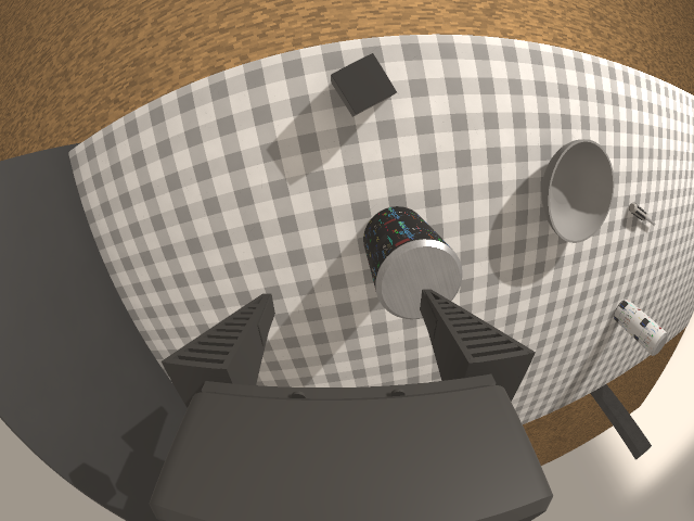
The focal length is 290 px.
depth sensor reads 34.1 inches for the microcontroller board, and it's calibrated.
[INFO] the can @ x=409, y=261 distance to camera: 8.5 inches
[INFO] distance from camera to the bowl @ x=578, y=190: 11.8 inches
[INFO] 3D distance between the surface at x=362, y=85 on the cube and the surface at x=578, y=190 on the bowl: 12.7 inches
